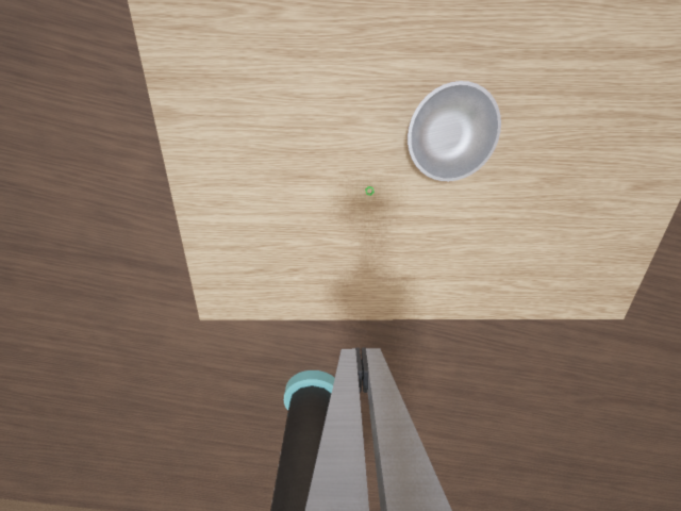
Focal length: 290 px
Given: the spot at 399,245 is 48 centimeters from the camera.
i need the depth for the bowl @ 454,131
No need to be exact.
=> 41 centimeters
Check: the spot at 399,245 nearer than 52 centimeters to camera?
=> yes
